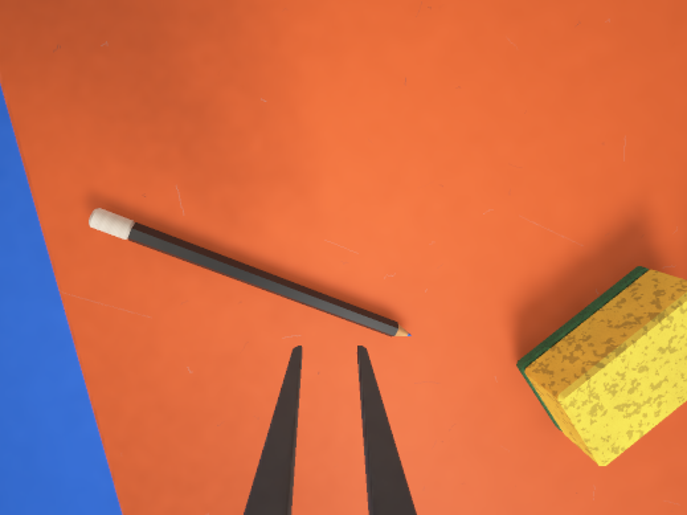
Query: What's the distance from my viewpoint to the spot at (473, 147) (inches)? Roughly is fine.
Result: 7 inches
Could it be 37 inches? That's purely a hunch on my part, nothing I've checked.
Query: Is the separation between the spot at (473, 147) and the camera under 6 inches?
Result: no
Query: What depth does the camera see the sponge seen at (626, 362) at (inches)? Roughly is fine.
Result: 8 inches
